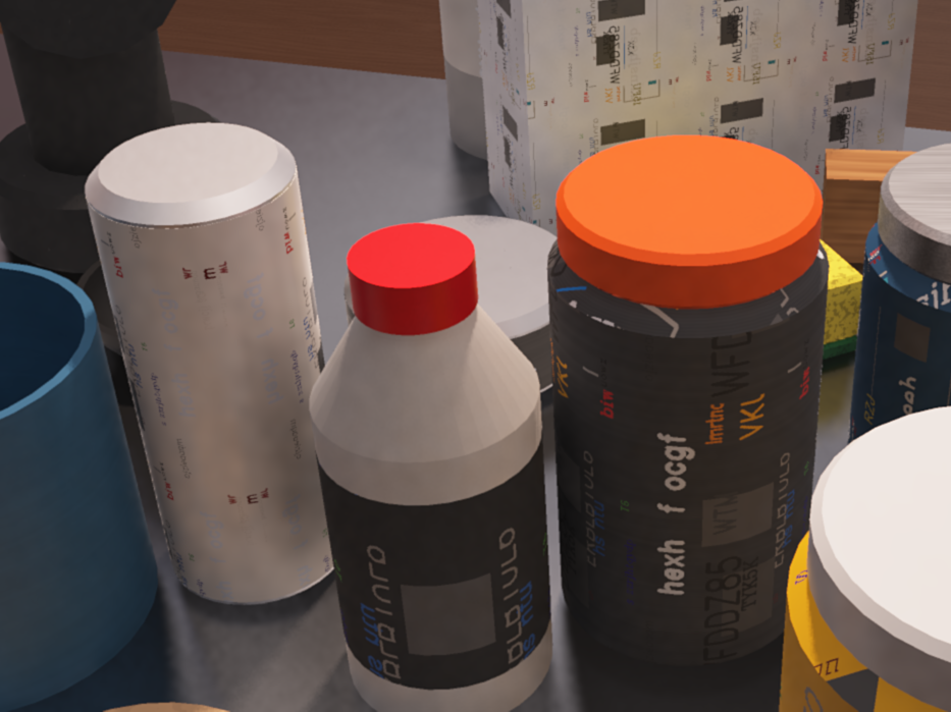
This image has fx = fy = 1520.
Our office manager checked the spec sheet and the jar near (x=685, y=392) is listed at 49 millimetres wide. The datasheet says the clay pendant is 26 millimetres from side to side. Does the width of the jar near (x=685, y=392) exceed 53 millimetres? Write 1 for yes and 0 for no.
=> 0
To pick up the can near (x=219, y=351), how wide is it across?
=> approximately 37 millimetres
